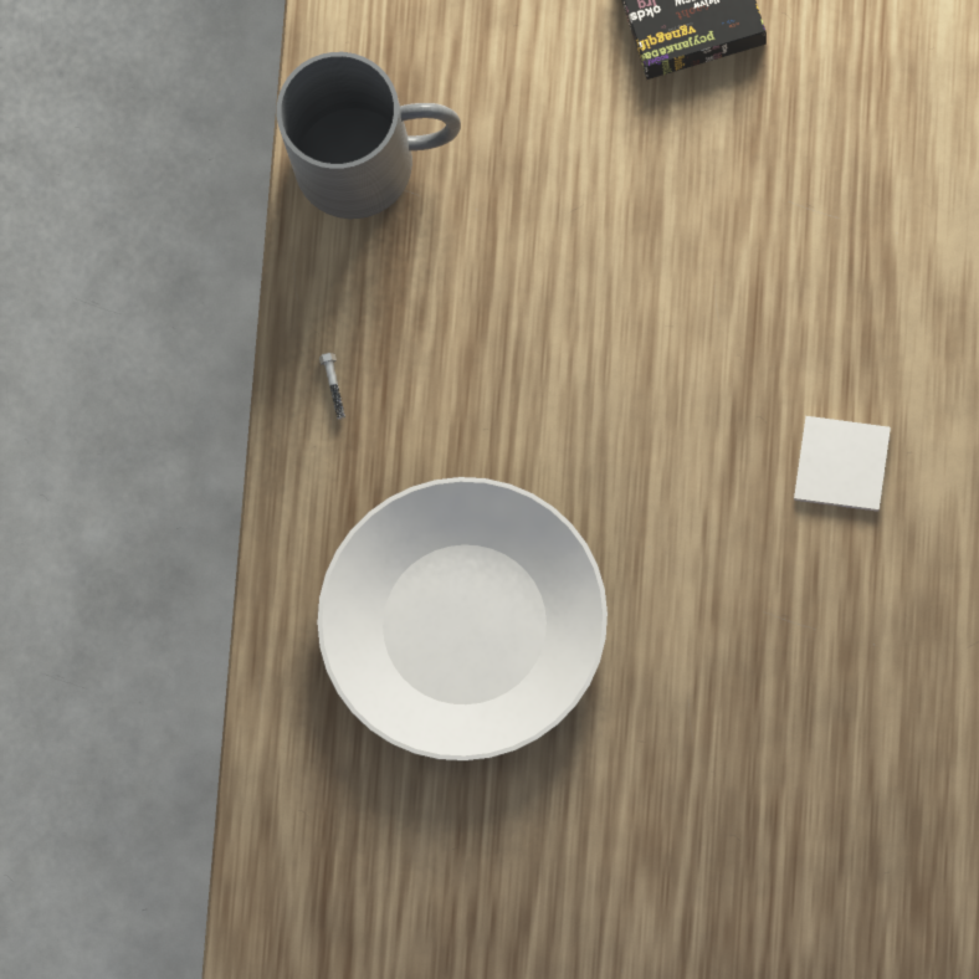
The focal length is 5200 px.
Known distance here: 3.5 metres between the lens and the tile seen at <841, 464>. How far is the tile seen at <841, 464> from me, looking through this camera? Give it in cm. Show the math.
Depth ≈ 350.0 cm (from the question)
No estimate is needed, so the answer is 350.0 cm.
